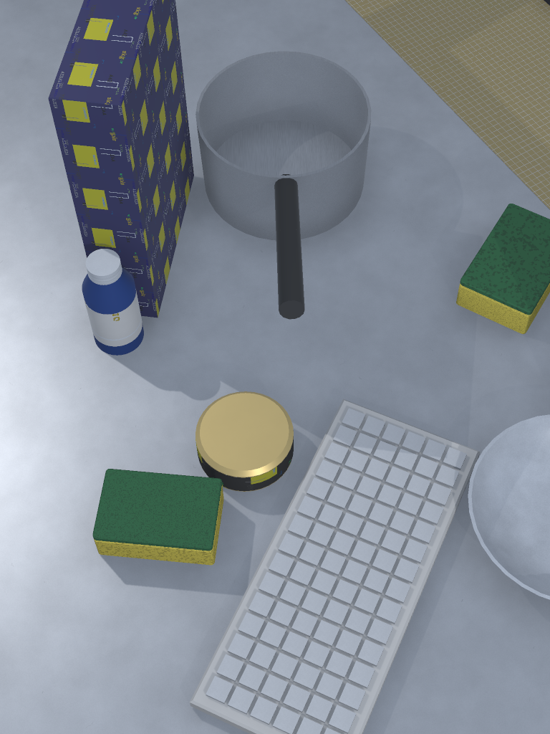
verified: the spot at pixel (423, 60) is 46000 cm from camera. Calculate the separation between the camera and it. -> That 46000 cm doesn't fit this picture. I'd estimate 228 cm.
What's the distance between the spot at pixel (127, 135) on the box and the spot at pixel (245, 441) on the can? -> about 27 cm
